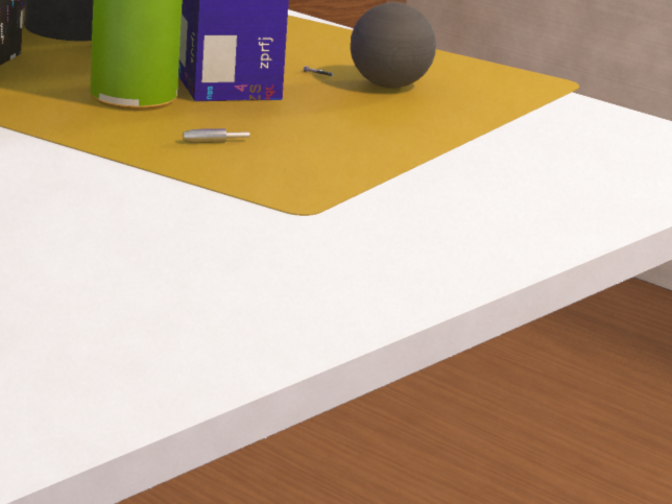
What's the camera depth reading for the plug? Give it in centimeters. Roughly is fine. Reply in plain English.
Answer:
The camera sees the plug at a depth of 143 cm.
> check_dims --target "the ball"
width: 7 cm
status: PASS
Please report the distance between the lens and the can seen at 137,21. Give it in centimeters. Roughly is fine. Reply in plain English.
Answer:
The can seen at 137,21 is at a depth of 157 cm.
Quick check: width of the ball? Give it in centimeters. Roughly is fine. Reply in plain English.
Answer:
The width of the ball is 7 cm.
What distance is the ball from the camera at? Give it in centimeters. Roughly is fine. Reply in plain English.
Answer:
The distance from the camera to the ball is 164 cm.
